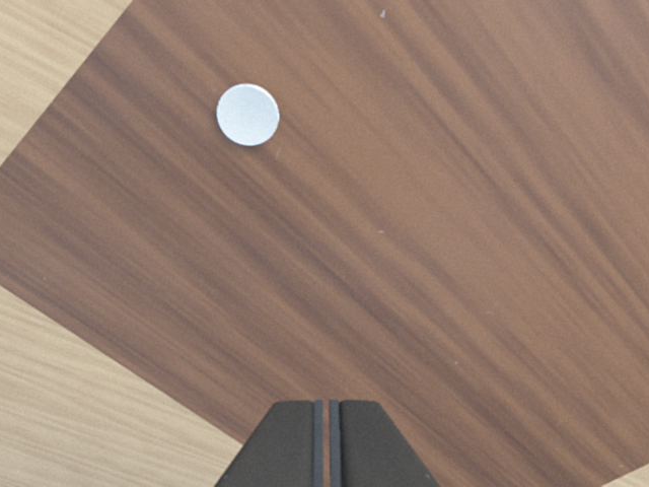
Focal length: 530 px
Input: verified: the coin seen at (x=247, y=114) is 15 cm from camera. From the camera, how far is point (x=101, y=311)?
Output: 18.8 cm
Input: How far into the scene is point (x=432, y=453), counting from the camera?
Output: 22.5 cm
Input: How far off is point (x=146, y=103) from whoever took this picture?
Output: 15.1 cm
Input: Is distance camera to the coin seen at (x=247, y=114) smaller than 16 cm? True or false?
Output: true
